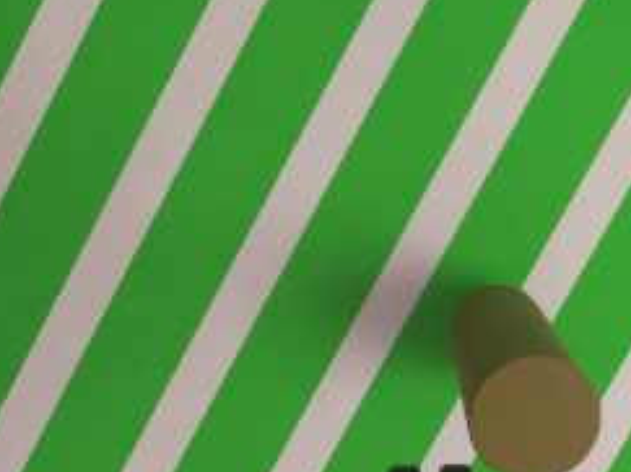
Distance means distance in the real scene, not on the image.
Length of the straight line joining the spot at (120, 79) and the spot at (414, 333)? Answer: 4.8 inches
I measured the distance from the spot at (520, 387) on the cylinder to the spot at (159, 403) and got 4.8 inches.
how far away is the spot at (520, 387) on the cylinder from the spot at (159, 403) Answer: 4.8 inches
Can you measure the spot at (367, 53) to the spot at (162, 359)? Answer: 4.4 inches
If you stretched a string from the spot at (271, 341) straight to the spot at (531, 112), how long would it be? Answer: 4.1 inches
